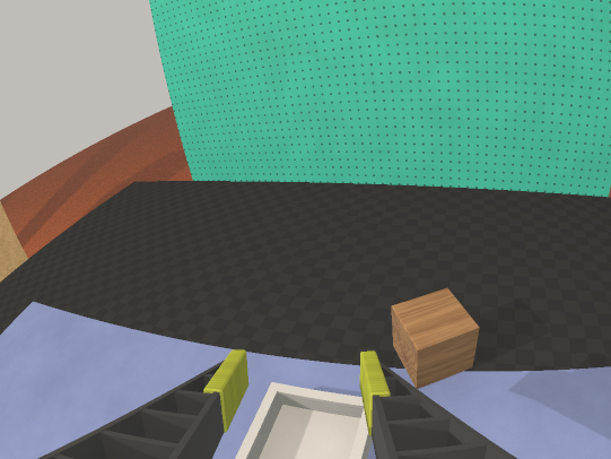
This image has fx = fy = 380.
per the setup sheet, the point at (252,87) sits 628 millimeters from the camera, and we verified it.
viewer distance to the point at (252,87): 628 millimeters.
